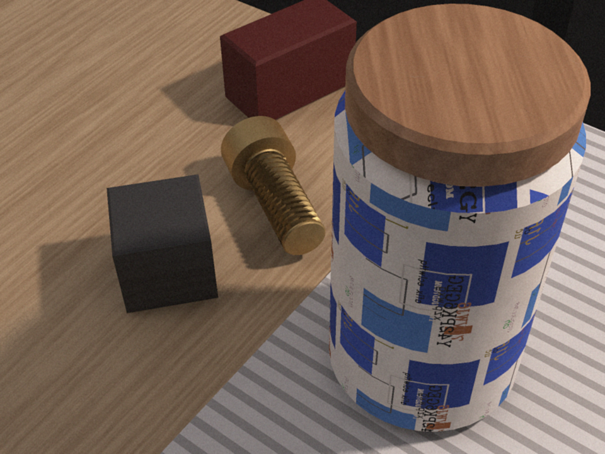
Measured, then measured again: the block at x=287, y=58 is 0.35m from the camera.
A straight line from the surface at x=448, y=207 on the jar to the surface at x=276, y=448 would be 0.11m long.
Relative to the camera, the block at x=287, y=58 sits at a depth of 0.35m.
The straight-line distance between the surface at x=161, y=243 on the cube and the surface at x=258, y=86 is 0.1m.
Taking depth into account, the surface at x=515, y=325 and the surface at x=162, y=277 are 0.12m apart.
